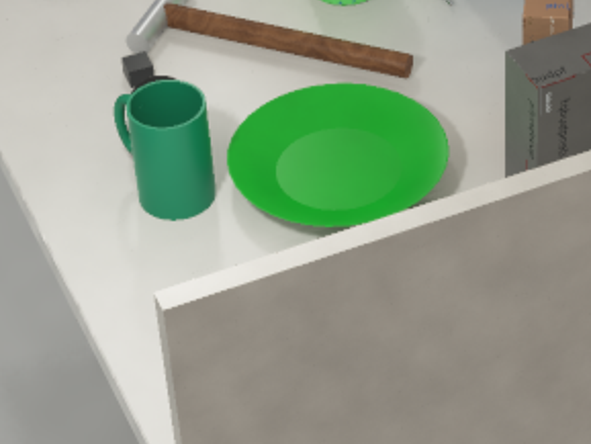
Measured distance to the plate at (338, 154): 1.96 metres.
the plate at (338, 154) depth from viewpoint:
1.96 metres
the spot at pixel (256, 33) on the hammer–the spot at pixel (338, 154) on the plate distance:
0.17 metres
